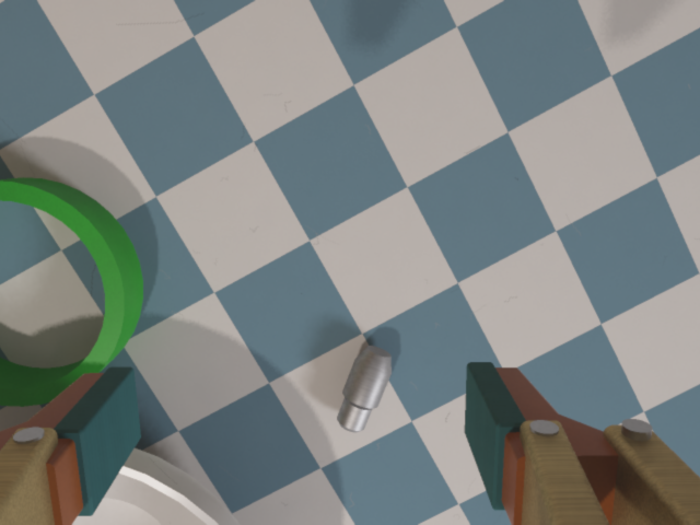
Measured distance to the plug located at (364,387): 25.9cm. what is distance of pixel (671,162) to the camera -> 26.1cm.
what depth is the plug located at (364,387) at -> 25.9cm.
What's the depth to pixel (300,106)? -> 25.3cm.
